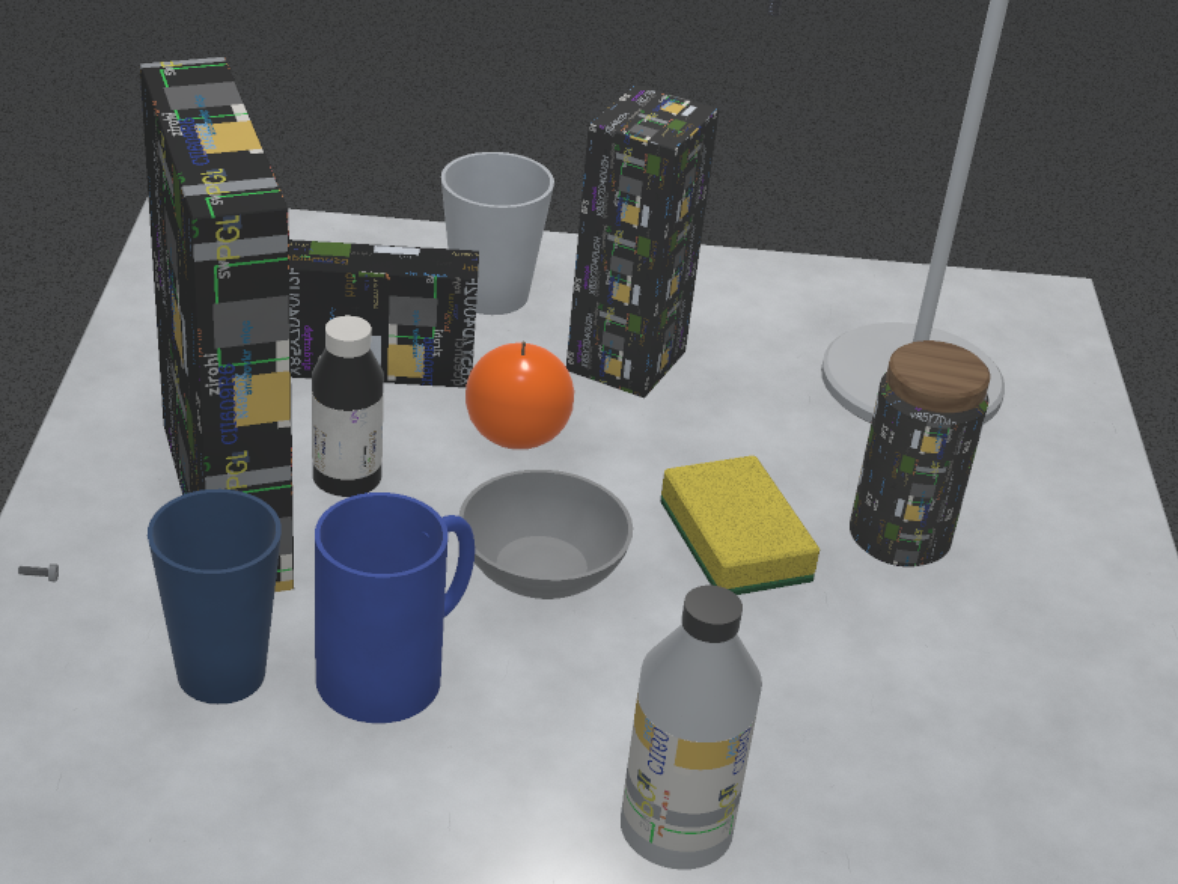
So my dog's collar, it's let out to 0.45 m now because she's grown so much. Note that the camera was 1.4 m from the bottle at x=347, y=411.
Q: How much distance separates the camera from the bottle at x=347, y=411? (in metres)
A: 1.4 m
